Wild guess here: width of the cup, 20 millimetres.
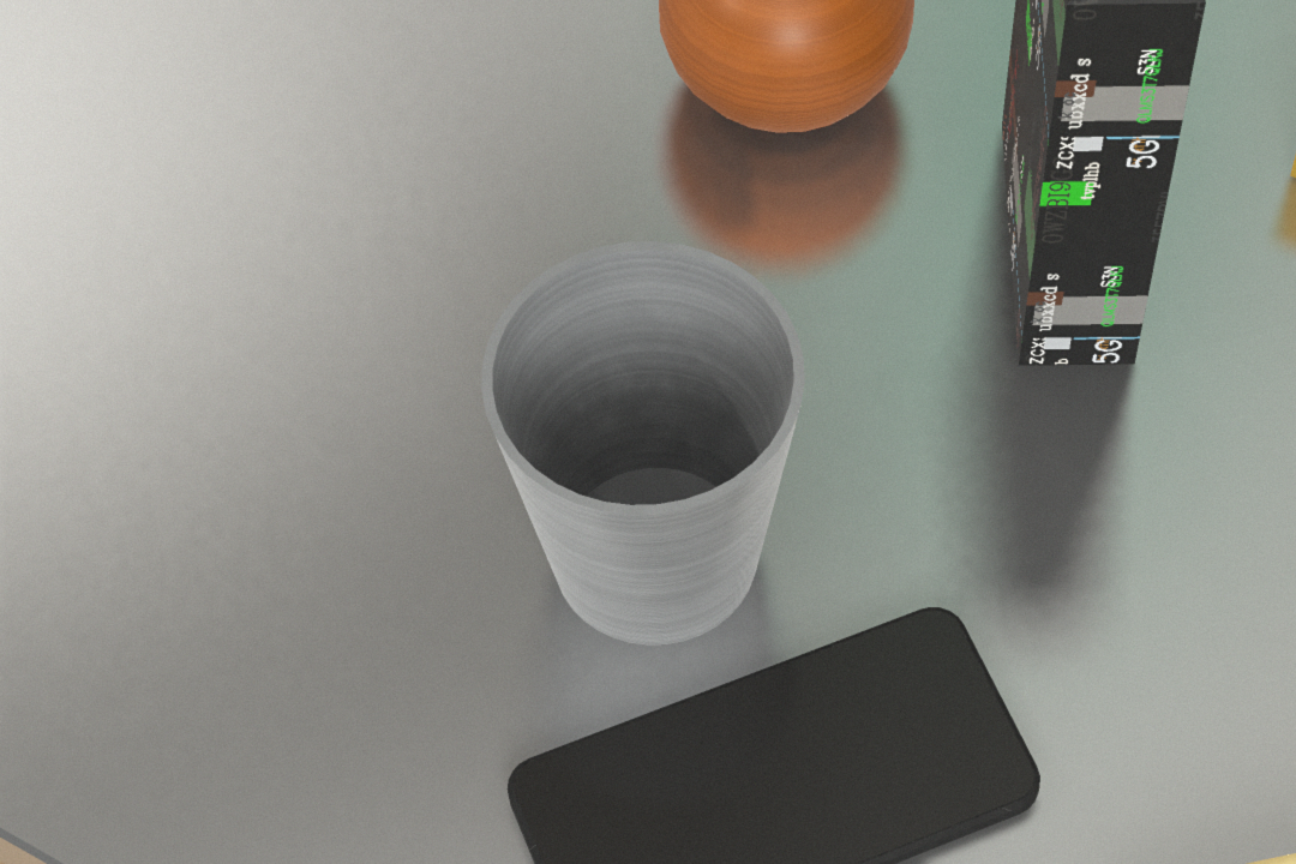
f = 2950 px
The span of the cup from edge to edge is 84 millimetres.
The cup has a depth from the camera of 900 millimetres.
